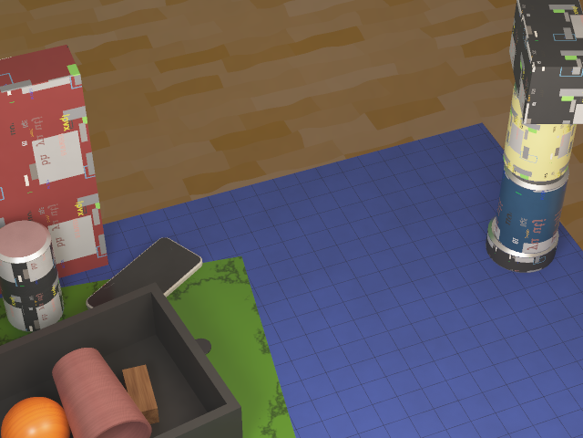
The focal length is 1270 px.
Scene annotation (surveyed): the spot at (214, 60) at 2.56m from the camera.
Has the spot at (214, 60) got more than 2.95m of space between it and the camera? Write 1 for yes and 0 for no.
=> 0
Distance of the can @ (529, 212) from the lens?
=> 1.18m
